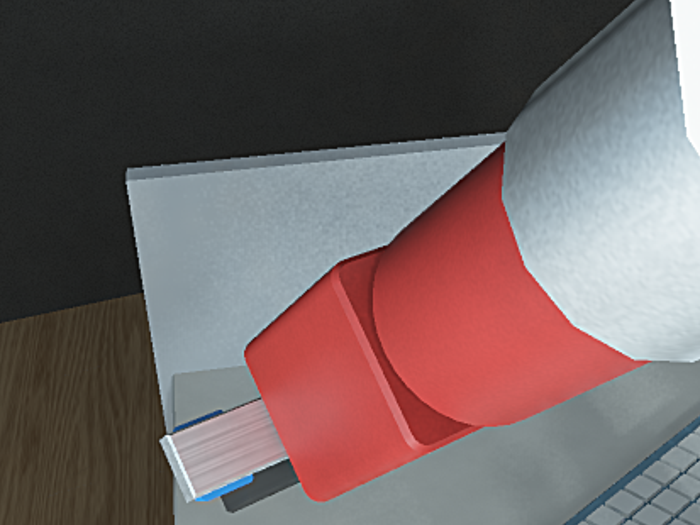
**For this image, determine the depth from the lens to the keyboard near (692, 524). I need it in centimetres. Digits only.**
65.8

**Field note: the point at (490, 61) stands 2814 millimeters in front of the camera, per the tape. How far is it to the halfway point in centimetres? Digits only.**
140.7

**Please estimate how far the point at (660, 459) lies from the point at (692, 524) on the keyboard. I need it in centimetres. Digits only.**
6.2

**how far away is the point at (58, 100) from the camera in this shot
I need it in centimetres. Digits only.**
249.4

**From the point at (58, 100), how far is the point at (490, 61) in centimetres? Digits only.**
101.5

